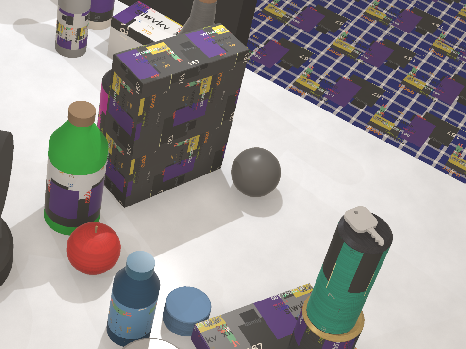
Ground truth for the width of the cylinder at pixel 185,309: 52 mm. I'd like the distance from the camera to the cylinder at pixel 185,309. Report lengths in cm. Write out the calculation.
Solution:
Physical span: about 5.2 cm (from the question)
Edge pixels: (164, 306), (209, 317)
Span in pixels = sqrt((209 - 164)^2 + (317 - 306)^2) = 46 px
Focal length: about 940 px
Depth = focal length * physical span / span in pixels = 940 * 5.2 / 46 = 106.3 cm
